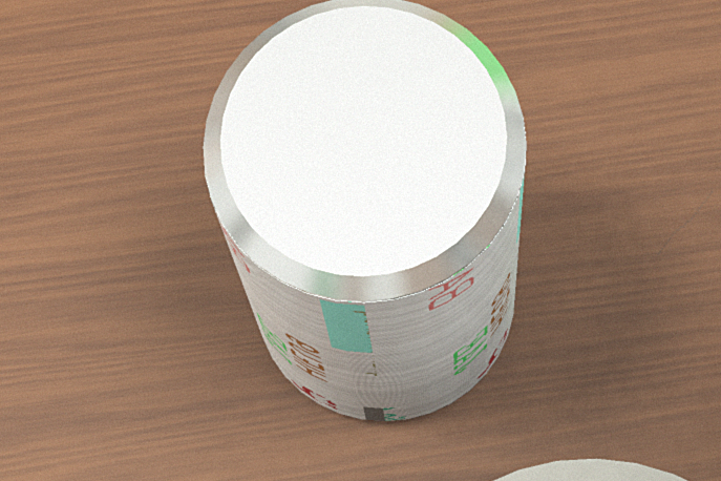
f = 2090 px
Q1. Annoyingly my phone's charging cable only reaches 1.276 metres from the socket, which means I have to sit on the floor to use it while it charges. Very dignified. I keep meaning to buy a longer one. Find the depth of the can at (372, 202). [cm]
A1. 42 centimetres

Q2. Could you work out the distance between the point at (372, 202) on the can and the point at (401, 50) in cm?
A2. 3.3 centimetres

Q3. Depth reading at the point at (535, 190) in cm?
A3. 54.7 centimetres

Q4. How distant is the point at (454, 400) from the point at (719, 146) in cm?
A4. 9.8 centimetres

